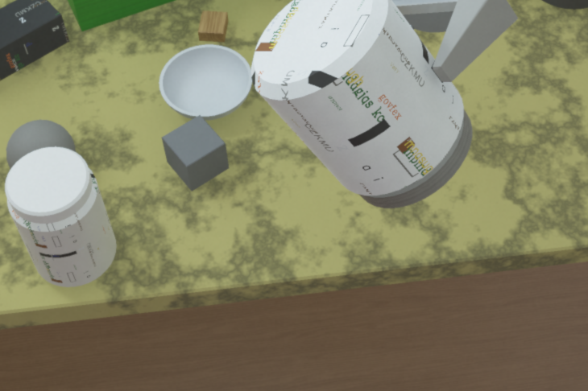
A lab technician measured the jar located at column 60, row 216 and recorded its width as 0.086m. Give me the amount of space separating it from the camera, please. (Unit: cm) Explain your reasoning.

True span ≈ 8.6 cm, as given
Opposite edges: (20, 235), (101, 198)
Span in pixels = √((101 - 20)² + (235 - 198)²) = 89 px
Focal length ≈ 1050 px
Depth = focal length · true span / span in pixels = 1050 · 8.6 / 89 = 101.5 cm
